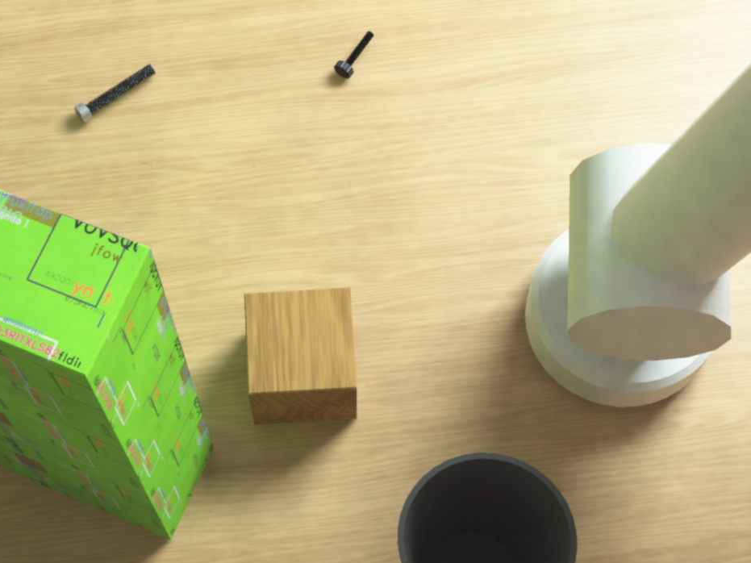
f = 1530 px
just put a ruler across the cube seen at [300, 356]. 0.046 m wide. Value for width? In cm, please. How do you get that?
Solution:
True size ≈ 4.6 cm, as given
No estimate is needed, so the answer is 4.6 cm.
